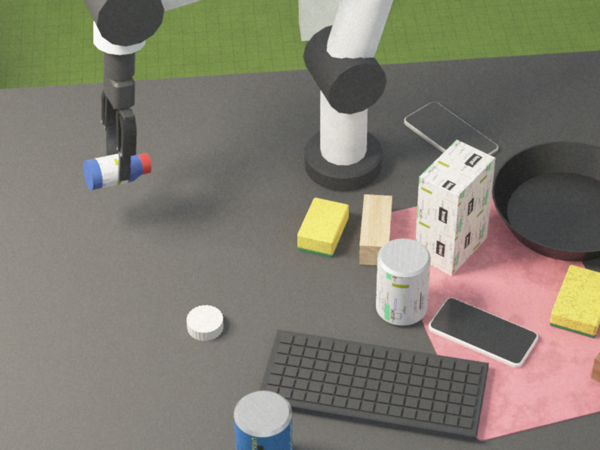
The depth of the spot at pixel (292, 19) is 3.74 meters.
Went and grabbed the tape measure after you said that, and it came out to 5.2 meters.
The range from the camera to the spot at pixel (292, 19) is 5.2 meters.
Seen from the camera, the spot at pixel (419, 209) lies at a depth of 3.05 meters.
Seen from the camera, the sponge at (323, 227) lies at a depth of 3.15 meters.
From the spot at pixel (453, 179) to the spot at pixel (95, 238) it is 0.77 meters.
